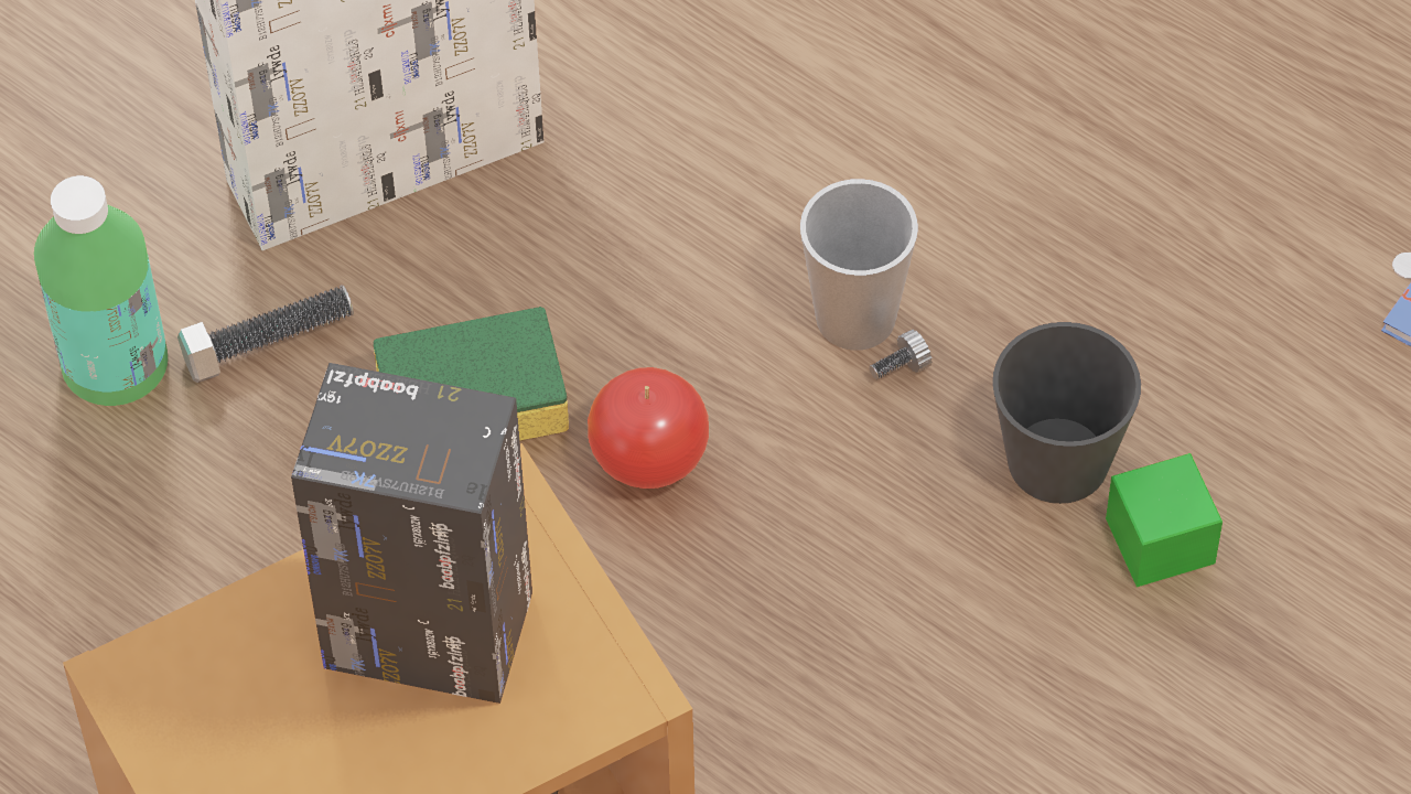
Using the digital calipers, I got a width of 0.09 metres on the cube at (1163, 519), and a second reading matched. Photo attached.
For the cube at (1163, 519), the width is 0.09 metres.
